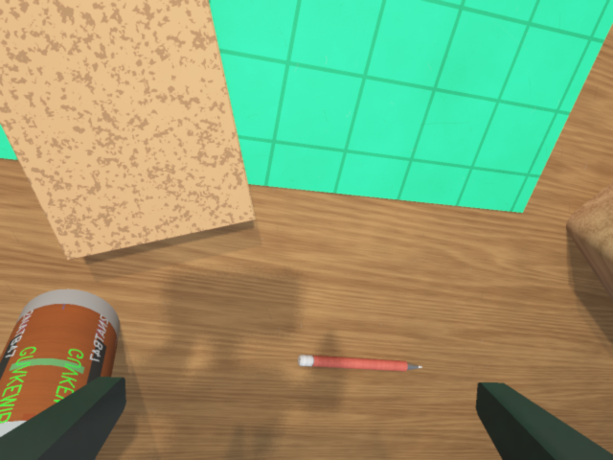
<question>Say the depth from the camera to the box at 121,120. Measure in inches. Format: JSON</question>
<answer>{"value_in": 9}</answer>
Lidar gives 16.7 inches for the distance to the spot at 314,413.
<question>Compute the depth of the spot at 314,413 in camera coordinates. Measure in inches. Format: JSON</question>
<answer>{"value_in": 16.7}</answer>
